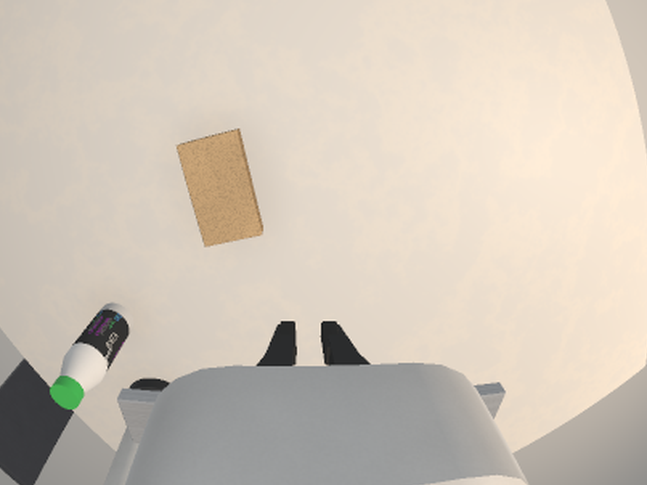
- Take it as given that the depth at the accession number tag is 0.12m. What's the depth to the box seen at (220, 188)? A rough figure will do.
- About 0.32m from the camera.
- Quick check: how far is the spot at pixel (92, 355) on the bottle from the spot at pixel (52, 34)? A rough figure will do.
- approx 0.32m
